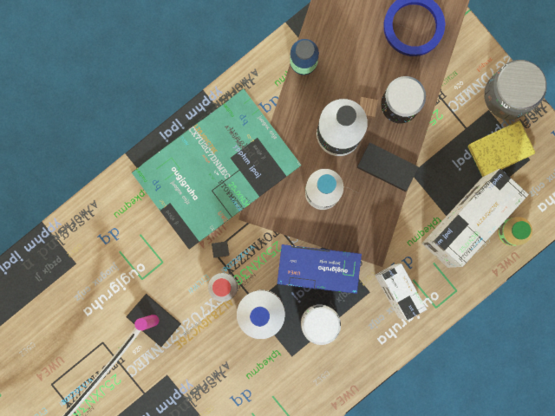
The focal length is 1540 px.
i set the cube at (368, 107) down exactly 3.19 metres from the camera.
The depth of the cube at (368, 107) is 3.19 metres.
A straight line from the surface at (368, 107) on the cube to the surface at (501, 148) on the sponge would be 0.29 metres long.
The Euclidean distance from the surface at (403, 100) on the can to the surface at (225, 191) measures 0.42 metres.
